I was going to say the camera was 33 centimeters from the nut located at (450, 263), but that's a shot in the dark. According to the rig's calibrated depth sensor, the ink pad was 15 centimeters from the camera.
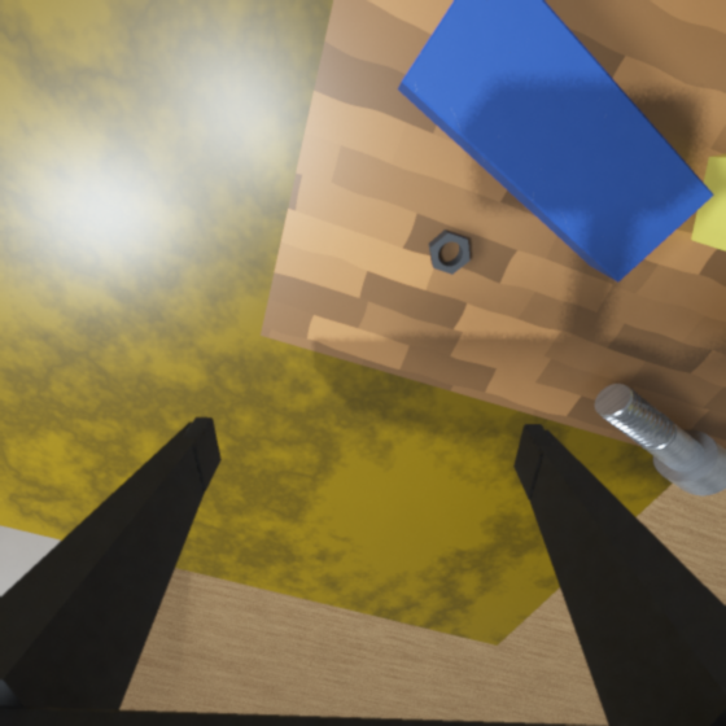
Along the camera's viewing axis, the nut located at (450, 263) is 18 centimeters out.
